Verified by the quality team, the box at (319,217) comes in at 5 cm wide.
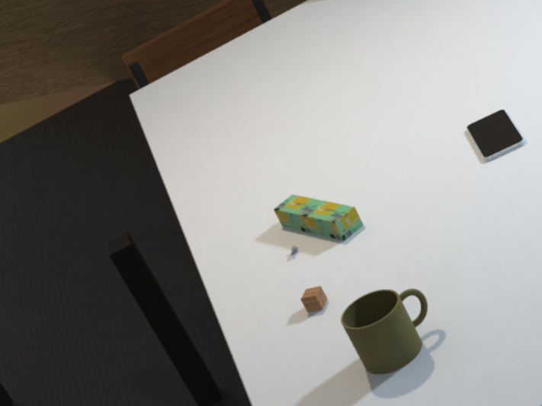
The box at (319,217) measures 5 cm across.
